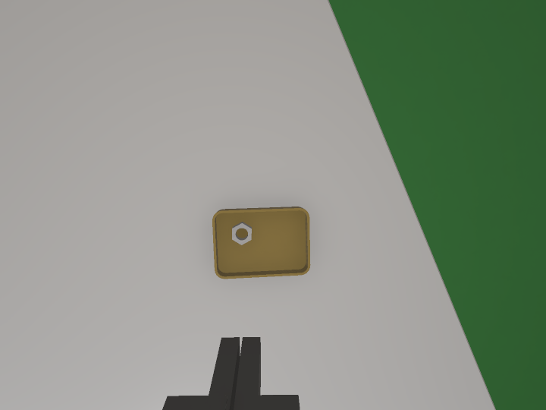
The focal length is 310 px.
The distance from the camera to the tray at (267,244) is 32.1 centimeters.
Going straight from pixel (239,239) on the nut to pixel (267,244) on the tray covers 3.1 centimeters.
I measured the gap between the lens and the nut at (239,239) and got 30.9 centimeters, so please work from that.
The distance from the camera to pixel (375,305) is 33.9 centimeters.
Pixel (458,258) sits 124.7 centimeters from the camera.
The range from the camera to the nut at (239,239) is 30.9 centimeters.
